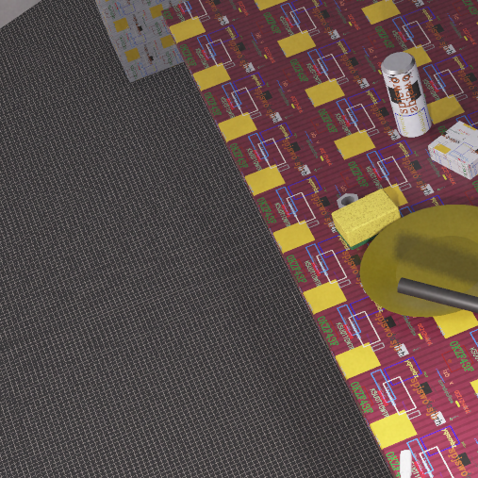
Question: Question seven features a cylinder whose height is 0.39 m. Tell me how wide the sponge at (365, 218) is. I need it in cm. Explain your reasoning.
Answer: Distance from the camera ≈ 333.8 cm
Edges: (357, 200), (375, 236)
Span in the image = √((375 - 357)² + (236 - 200)²) = 40 px
Focal length ≈ 2240 px
Real span = distance from the camera × span in the image / focal length = 333.8 × 40 / 2240 = 6.0 cm
